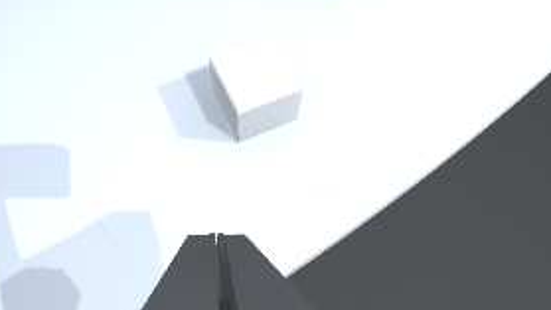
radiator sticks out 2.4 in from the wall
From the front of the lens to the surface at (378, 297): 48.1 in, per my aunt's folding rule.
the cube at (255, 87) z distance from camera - 12.2 in
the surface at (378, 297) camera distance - 48.1 in
